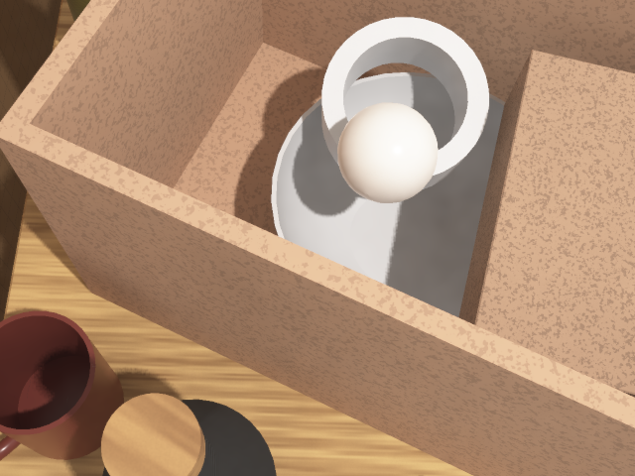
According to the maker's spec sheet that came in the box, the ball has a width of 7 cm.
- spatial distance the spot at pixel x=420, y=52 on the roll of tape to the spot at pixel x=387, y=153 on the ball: 14.9 cm.
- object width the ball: 7 cm.
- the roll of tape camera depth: 66.3 cm.
